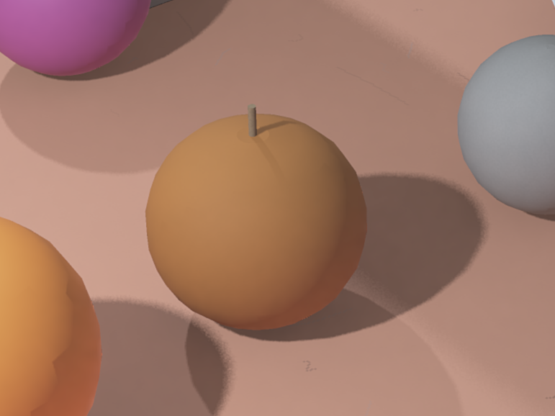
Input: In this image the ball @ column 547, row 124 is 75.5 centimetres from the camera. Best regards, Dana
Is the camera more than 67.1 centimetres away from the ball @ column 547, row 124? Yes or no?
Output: Yes
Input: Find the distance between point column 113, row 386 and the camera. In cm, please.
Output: 72.3 centimetres
